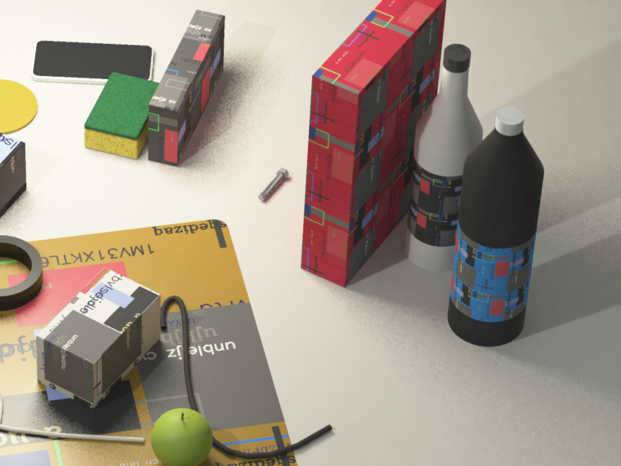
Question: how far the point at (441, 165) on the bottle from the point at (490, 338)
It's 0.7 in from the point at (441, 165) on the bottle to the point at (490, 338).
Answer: I think there's been a mix-up: it looks like 0.7 feet, not 0.7 in.

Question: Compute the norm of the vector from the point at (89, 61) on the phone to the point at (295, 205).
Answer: 1.2 feet.

